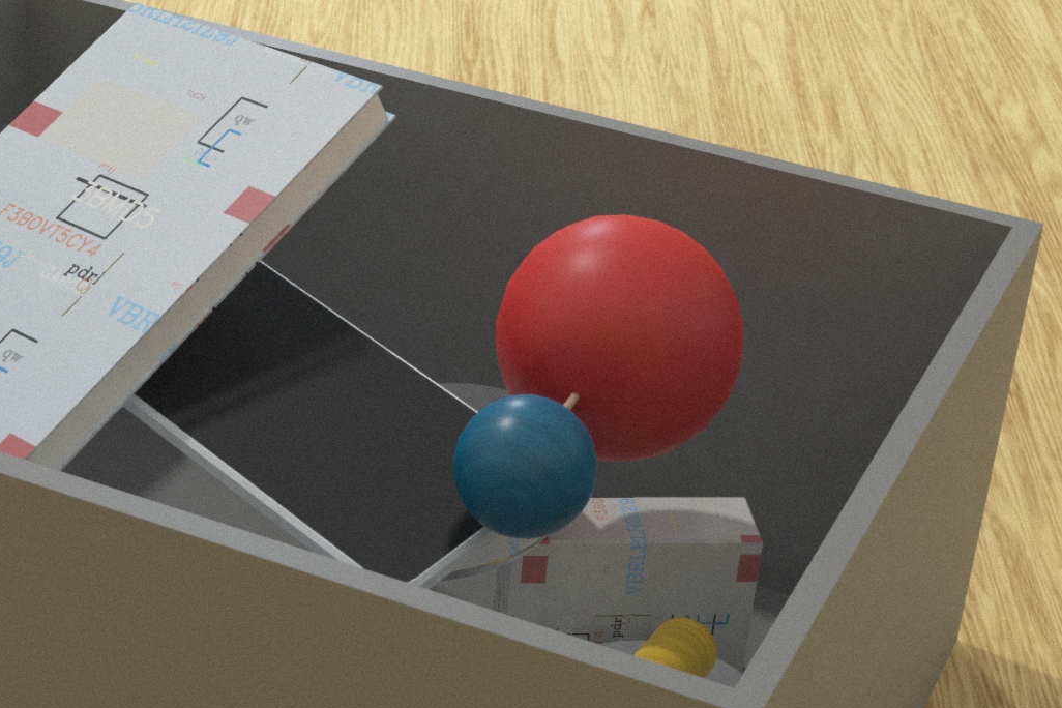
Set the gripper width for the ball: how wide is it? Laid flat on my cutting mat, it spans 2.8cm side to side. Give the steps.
True span = 2.8 cm (as stated)
So the width is 2.8 cm.
